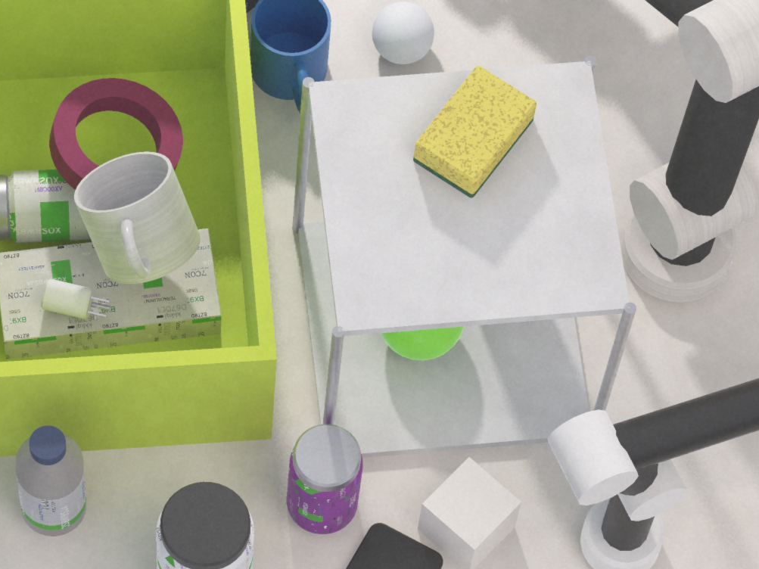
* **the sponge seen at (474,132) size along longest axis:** 0.1 m
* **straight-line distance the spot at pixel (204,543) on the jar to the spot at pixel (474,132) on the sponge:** 0.4 m
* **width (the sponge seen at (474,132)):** 0.06 m
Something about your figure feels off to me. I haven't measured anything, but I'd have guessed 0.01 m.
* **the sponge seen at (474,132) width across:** 0.06 m
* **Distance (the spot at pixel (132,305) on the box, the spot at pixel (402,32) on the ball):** 0.36 m
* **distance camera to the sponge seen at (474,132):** 2.6 m
